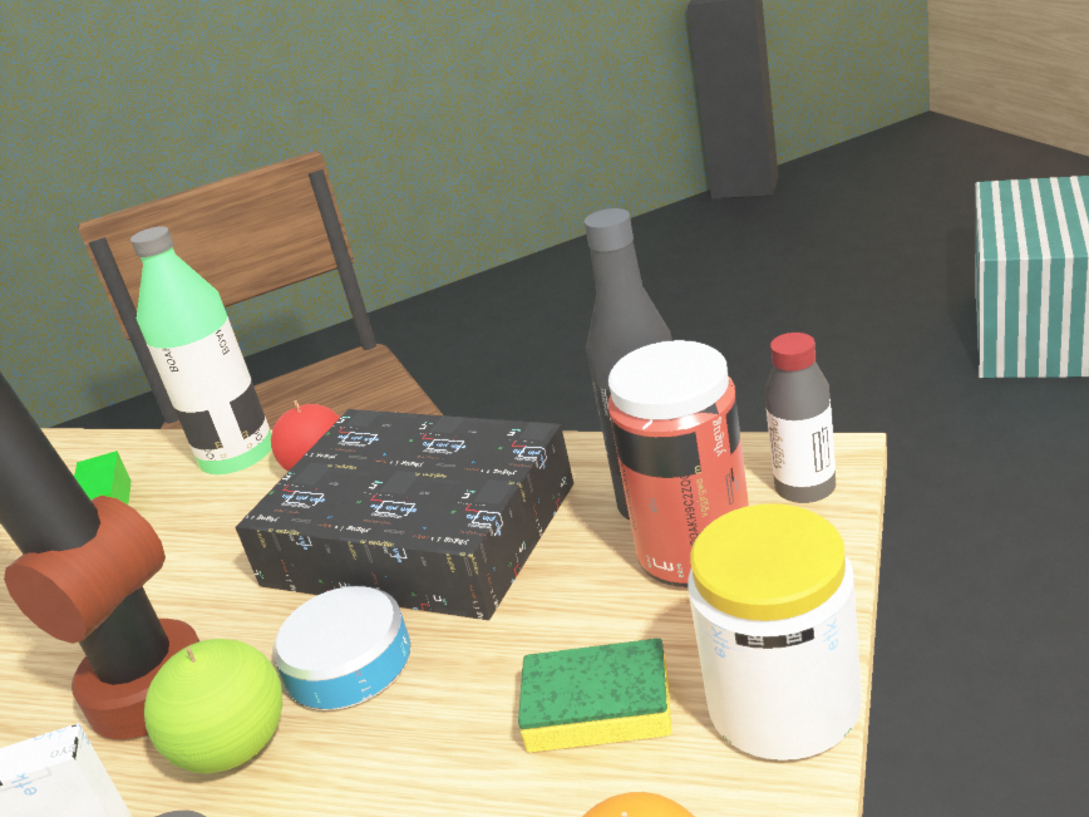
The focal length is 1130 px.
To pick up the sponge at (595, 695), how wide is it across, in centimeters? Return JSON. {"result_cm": 5.9}
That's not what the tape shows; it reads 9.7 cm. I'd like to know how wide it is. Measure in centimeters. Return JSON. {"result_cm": 9.7}
